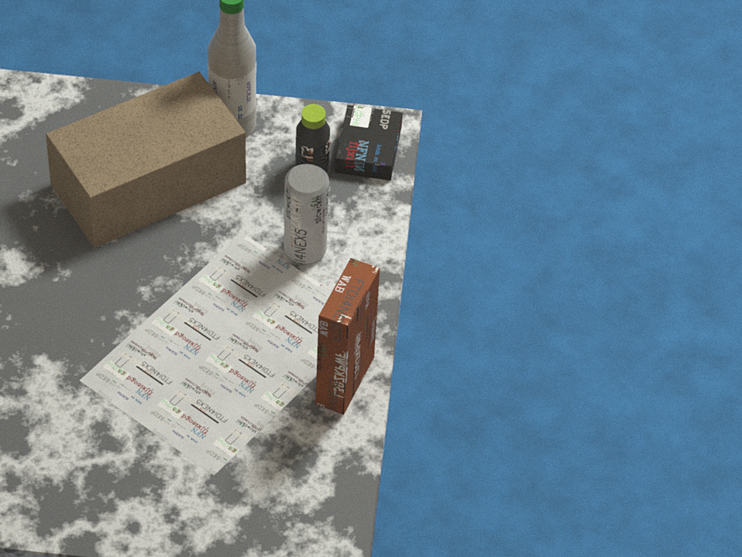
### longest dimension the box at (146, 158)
0.24 m

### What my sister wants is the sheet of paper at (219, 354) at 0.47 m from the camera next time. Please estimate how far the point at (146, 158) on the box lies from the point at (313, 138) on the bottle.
0.21 m

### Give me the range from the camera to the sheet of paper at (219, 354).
2.98 m

